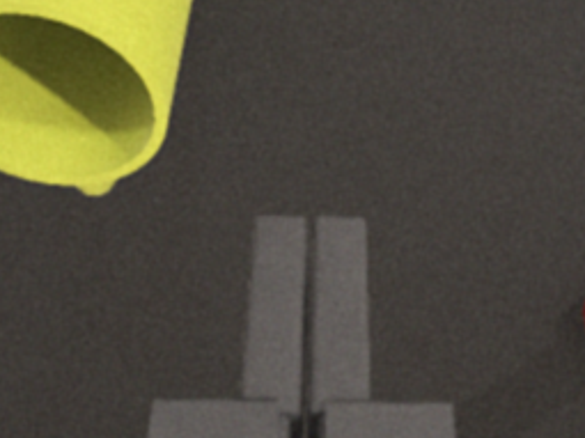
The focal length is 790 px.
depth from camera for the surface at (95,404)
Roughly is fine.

23 inches

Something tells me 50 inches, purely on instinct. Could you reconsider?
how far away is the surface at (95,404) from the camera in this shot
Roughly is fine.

23 inches

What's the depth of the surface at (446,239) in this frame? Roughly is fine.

16 inches

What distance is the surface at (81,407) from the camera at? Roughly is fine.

23 inches

